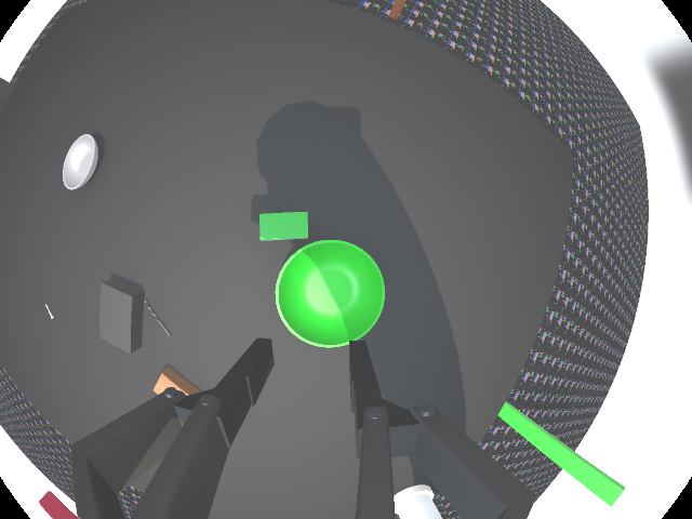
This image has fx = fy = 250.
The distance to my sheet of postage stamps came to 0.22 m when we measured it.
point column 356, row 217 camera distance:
0.3 m
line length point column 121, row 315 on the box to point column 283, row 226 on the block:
0.25 m
